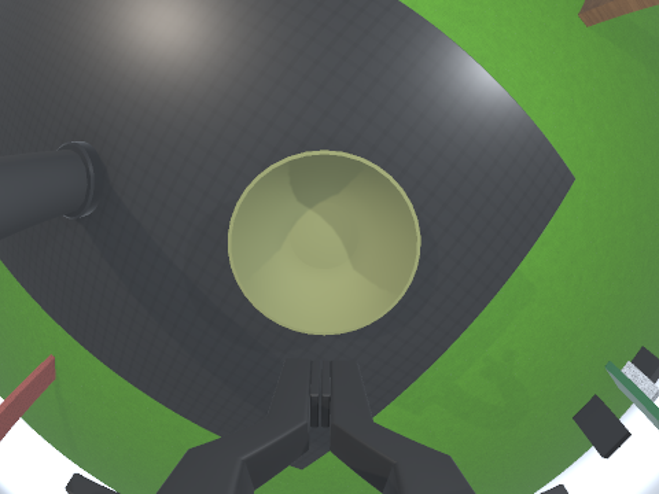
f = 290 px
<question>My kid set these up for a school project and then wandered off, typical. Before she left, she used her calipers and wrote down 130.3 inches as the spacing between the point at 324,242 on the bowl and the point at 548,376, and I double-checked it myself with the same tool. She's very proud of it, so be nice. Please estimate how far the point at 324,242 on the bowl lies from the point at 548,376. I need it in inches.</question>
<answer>130.3</answer>
